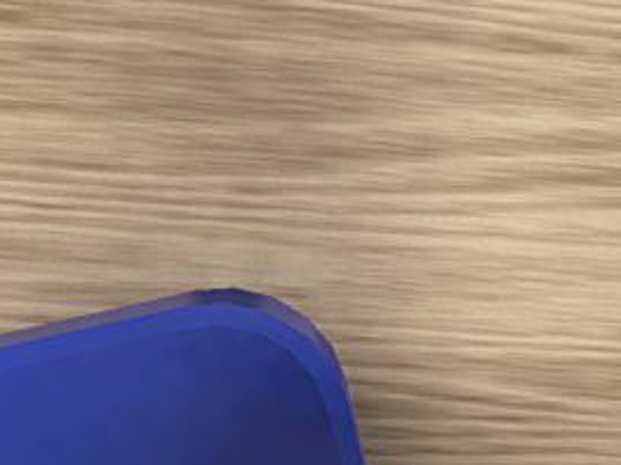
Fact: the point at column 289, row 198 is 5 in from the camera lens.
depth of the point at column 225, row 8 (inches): 4.9
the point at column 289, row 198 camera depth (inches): 5
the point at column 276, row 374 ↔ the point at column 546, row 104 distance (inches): 2.4
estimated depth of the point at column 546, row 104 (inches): 4.9
